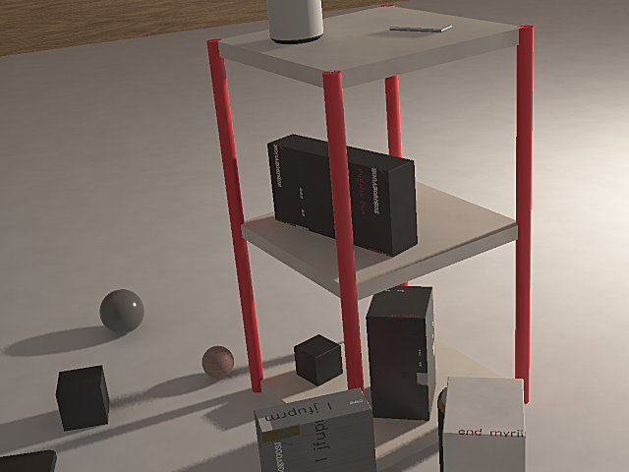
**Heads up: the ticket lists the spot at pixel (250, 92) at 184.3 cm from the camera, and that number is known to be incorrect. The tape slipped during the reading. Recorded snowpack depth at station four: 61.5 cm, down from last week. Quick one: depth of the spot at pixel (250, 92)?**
243 cm

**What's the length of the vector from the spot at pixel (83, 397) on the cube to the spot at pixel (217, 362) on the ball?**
16.5 cm

